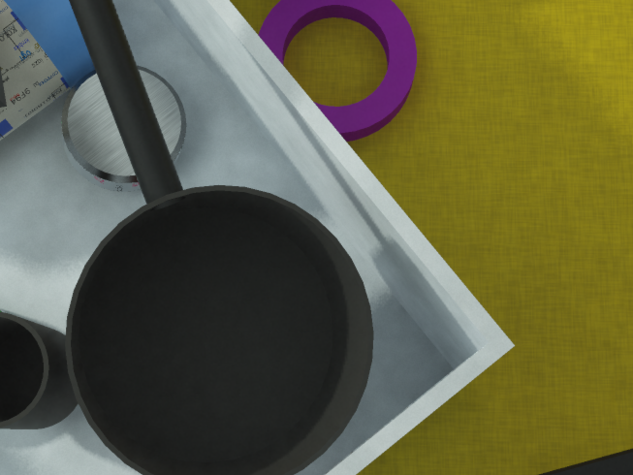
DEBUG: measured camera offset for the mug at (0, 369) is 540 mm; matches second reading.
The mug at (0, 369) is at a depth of 540 mm.
